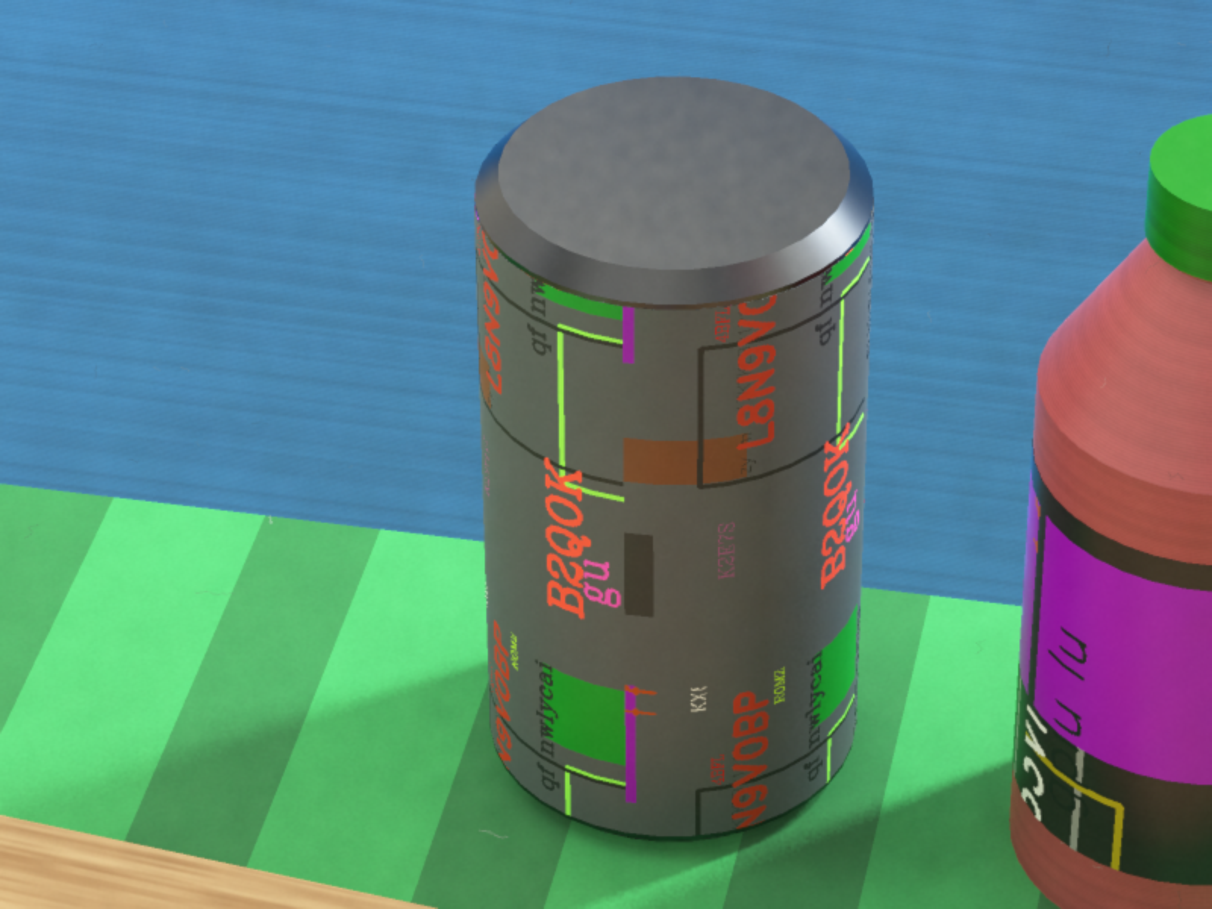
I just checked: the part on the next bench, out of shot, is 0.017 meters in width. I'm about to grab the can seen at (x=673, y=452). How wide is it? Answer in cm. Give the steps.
Depth ≈ 75.4 cm
Edges: (482, 459), (864, 459)
Apparent span = 864 - 482 = 382 px
Focal length ≈ 4450 px
Real span = depth * apparent span / focal length = 75.4 * 382 / 4450 = 6.5 cm
